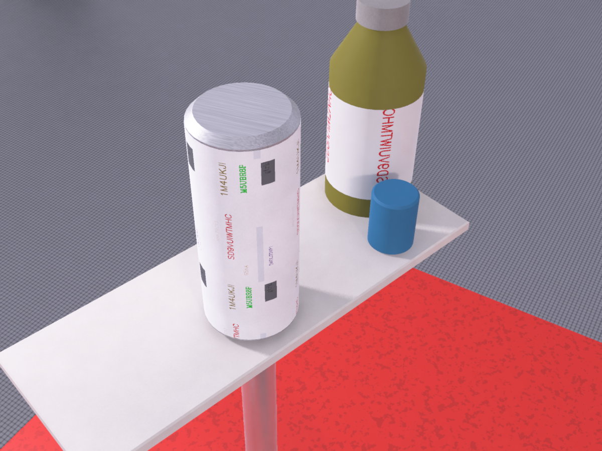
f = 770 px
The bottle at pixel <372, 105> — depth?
17.3 inches

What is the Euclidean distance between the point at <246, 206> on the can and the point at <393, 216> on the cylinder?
4.9 inches

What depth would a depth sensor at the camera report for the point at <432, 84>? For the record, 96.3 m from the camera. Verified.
That 96.3 m doesn't fit this picture. I'd estimate 96.3 inches.

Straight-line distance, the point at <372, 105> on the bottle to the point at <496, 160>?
70.1 inches

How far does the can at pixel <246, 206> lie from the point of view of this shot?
13.8 inches

